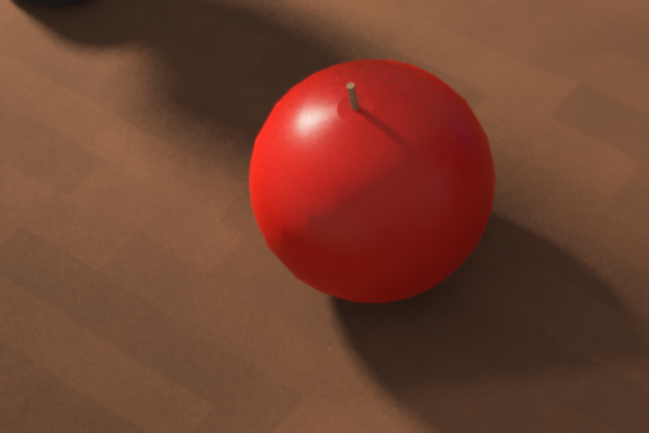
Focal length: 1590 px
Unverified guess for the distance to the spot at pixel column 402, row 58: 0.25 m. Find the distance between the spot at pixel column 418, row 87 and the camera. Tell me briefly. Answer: The depth is 0.499 m.
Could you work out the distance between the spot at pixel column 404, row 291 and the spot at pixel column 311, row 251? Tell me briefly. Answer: The distance is about 0.034 m.
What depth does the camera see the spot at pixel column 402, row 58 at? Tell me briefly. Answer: Looks like 0.601 m.
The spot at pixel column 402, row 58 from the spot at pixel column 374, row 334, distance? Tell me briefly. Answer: Roughly 0.124 m.
